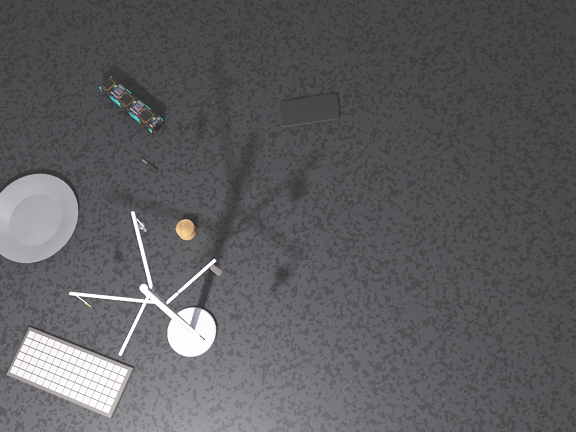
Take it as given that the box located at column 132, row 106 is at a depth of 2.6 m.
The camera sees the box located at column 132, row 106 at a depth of 2.6 m.
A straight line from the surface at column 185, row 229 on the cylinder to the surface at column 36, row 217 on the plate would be 0.4 m long.
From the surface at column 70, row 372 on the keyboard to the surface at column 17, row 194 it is 0.5 m.
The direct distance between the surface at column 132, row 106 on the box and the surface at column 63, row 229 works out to 0.4 m.
